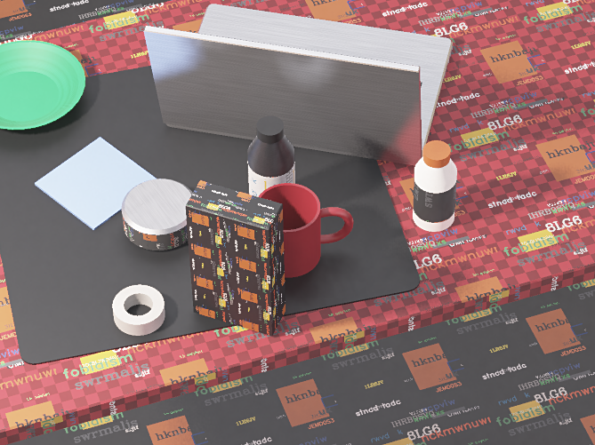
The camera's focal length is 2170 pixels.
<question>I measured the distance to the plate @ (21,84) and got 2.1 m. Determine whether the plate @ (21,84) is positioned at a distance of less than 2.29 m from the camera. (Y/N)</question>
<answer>Y</answer>
